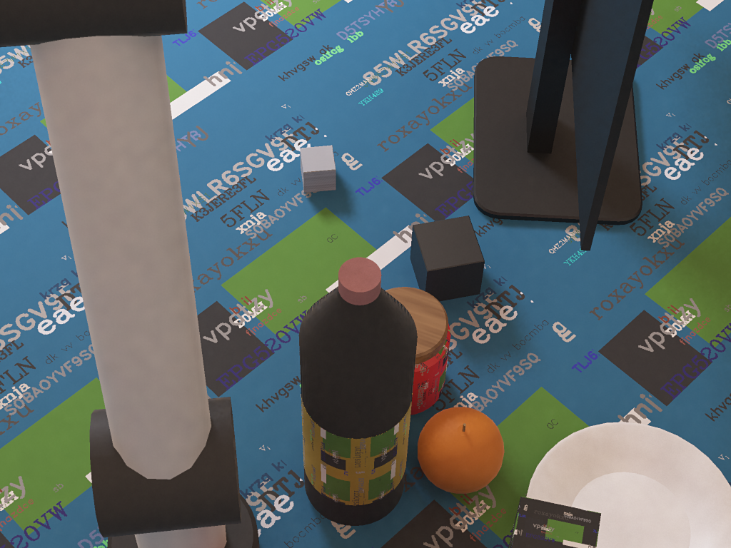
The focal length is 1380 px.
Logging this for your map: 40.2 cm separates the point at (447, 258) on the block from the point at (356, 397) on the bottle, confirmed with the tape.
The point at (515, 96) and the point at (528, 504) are 76.8 cm apart.
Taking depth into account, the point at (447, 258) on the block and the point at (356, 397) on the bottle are 40.2 cm apart.
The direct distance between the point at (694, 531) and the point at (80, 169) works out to 86.2 cm.
